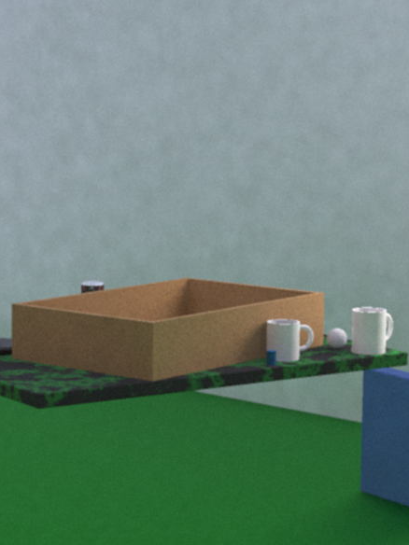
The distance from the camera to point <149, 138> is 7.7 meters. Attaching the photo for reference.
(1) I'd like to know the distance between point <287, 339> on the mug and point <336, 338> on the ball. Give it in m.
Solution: Approx. 0.19 meters
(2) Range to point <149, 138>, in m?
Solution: 7.7 meters
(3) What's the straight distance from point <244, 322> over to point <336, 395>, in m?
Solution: Approx. 3.23 meters
